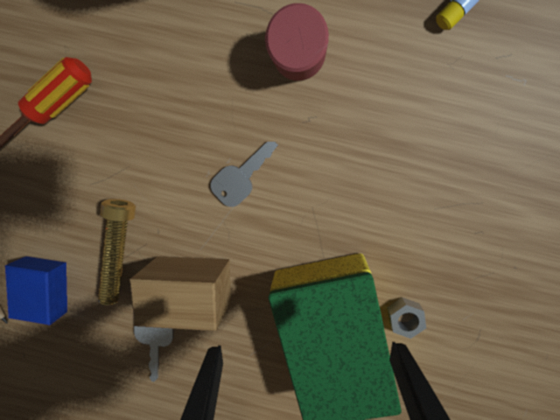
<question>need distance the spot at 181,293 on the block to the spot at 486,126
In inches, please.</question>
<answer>7.3</answer>
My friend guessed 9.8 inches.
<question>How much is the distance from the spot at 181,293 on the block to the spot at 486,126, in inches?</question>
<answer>7.3</answer>
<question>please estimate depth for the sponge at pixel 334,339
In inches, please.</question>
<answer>7.3</answer>
